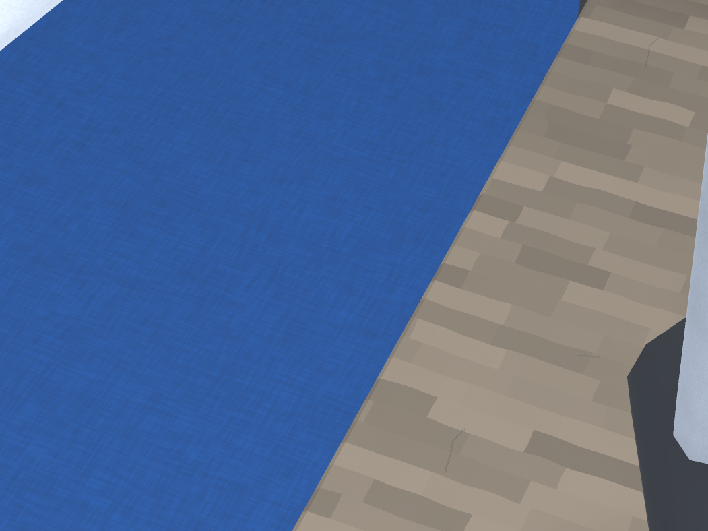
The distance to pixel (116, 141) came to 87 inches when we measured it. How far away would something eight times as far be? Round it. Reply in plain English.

That comes to 696 inches.

